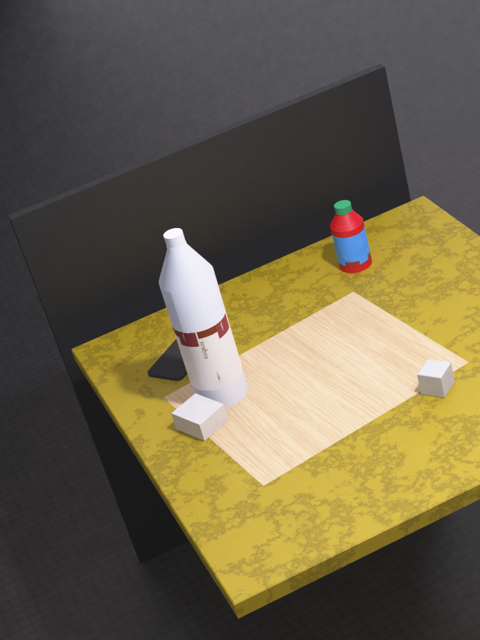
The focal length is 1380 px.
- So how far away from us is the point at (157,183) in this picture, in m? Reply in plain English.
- About 2.51 m.
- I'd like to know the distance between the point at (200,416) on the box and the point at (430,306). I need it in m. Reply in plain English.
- That's roughly 0.45 m.
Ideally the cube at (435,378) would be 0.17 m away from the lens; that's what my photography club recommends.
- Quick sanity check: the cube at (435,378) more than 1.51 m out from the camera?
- yep
